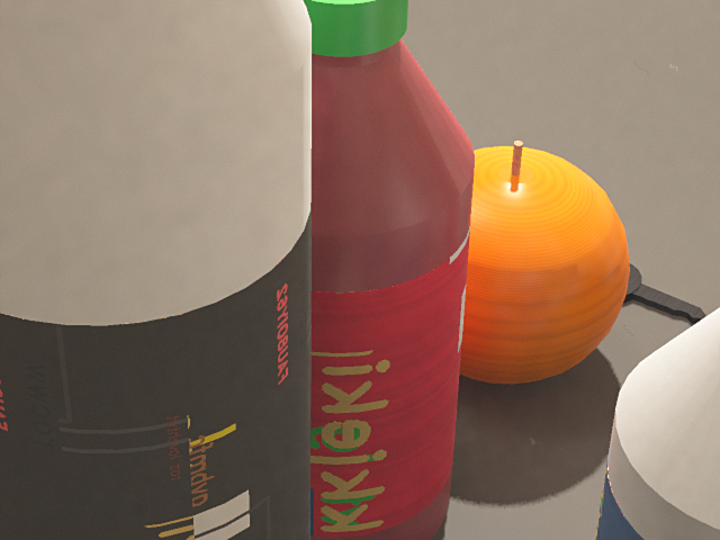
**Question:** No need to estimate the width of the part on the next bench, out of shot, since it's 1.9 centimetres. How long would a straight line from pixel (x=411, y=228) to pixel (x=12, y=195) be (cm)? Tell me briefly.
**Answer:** Around 12.5 centimetres, point to point.

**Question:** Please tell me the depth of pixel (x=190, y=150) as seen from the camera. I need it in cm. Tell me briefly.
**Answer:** It's about 27.7 centimetres away.

